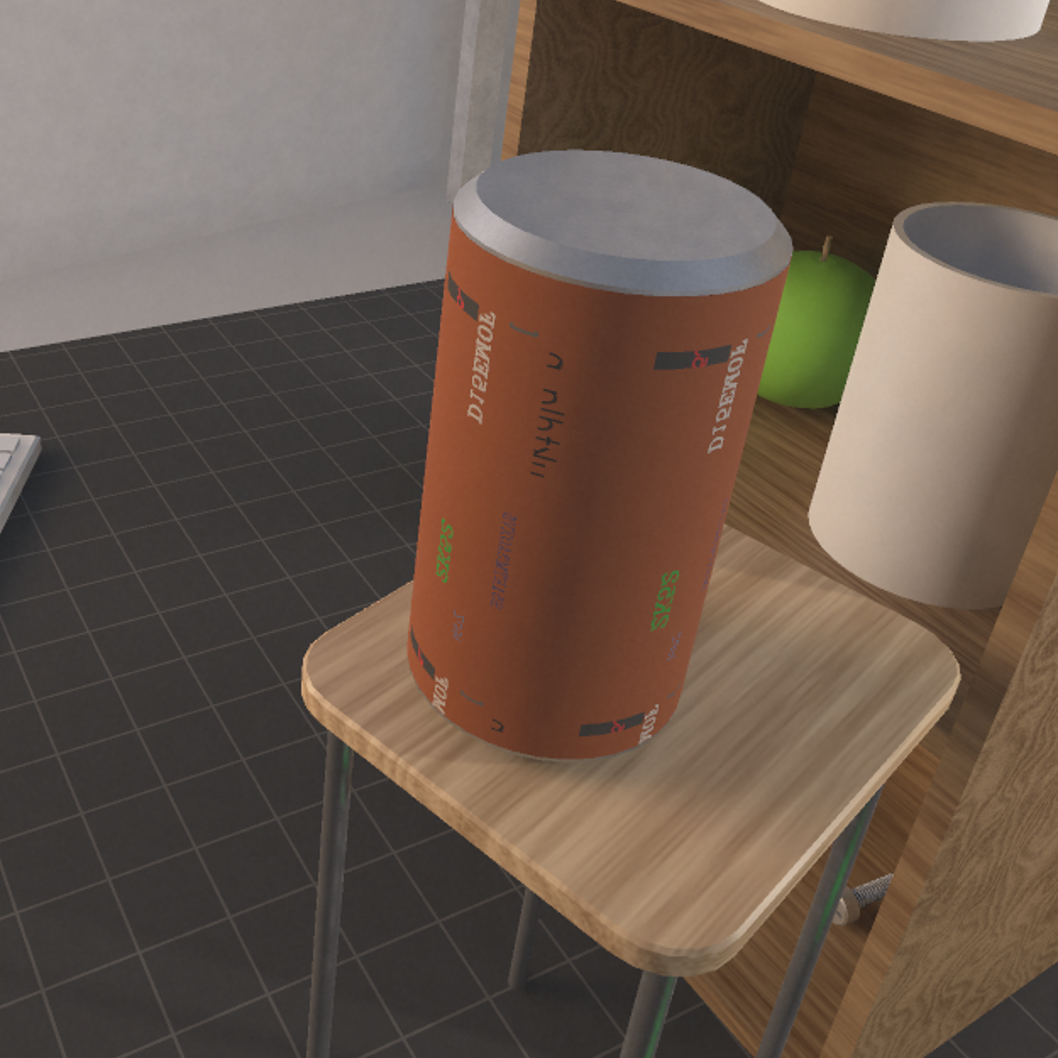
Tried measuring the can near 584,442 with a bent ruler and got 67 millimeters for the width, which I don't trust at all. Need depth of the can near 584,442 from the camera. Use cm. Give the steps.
True size ≈ 6.2 cm
Opposite edges: (431, 417), (730, 492)
Apparent size = √((730 − 431)² + (492 − 417)²) = 308 px
Focal length ≈ 1260 px
Distance from the camera = focal length × true size ÷ apparent size = 1260 × 6.2 ÷ 308 = 25.4 cm
